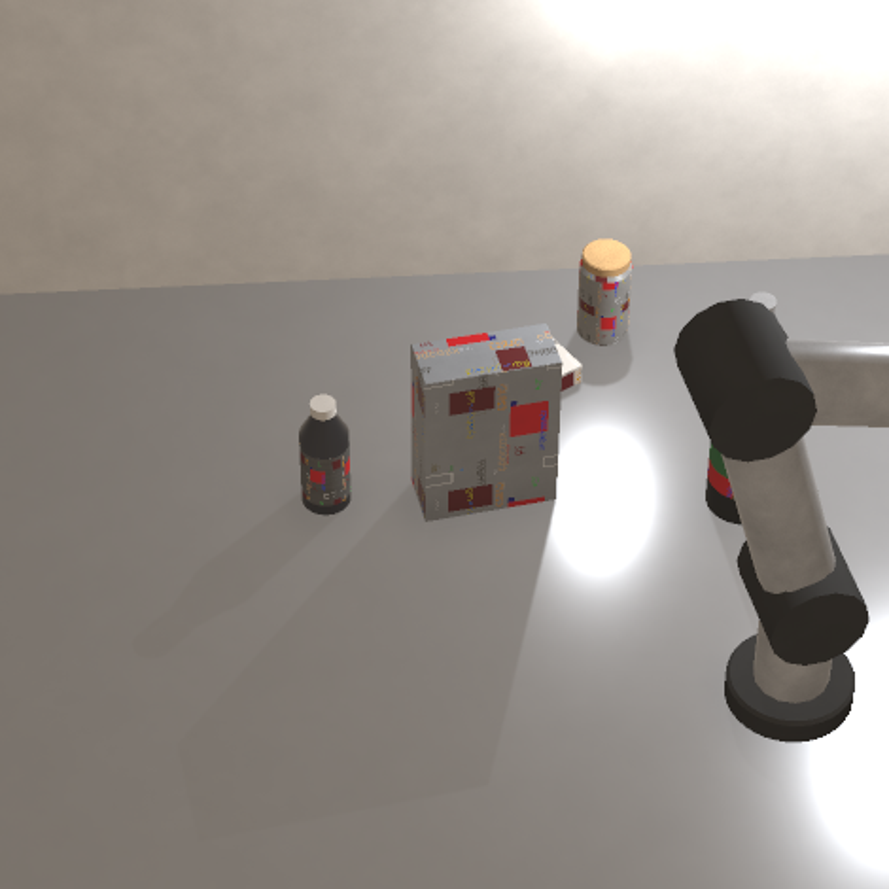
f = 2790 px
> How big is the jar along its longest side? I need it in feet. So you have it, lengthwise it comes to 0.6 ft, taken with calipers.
0.6 ft.
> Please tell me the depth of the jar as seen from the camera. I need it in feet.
15.2 ft.
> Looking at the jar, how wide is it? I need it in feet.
0.3 ft.
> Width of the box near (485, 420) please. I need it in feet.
0.7 ft.
